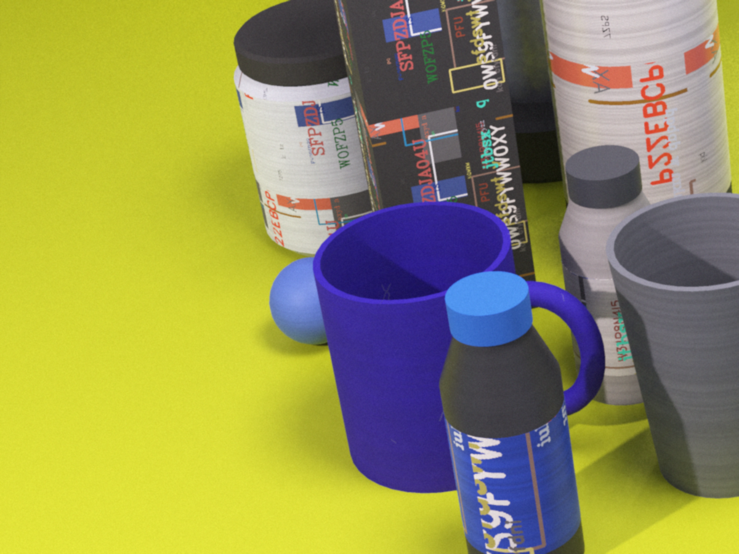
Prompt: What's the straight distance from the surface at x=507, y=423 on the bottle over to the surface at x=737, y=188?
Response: 319 mm.

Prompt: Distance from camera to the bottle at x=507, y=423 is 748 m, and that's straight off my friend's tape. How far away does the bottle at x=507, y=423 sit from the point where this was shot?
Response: I think there's been a mix-up: it looks like 748 mm, not 748 m.

